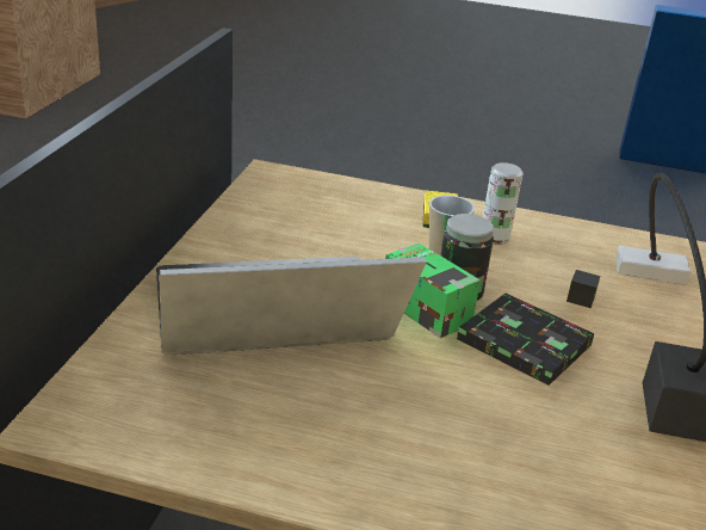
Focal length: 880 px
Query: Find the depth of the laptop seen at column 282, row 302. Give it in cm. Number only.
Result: 110.7
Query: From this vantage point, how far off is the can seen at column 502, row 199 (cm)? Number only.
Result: 146.7
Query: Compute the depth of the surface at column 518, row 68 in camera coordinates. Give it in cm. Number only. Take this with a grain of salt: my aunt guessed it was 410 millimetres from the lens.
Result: 446
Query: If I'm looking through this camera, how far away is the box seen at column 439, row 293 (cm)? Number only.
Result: 123.3
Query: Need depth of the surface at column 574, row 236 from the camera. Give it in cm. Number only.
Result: 156.2
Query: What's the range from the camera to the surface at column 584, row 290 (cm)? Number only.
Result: 135.2
